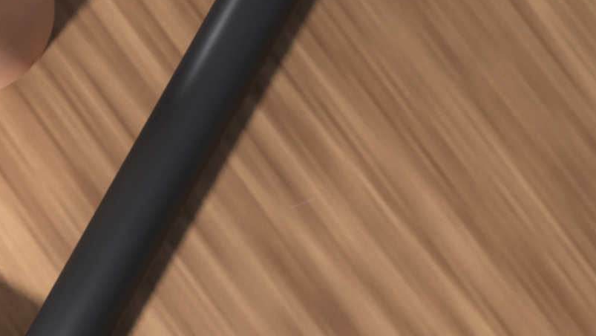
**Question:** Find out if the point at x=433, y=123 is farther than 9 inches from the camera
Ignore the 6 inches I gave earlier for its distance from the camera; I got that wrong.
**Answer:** Yes.

